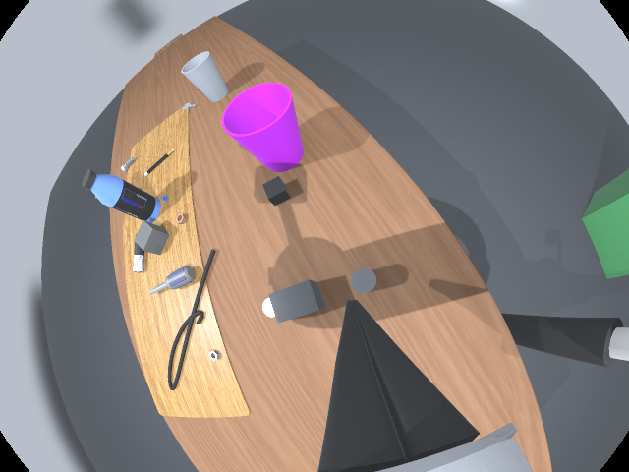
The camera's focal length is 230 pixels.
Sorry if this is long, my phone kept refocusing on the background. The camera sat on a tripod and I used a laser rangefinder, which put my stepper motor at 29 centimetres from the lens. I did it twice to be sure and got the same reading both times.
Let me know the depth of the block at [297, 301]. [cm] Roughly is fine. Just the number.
23
